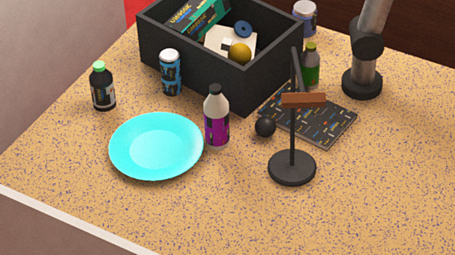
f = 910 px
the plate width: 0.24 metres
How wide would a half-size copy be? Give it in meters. 0.12 metres
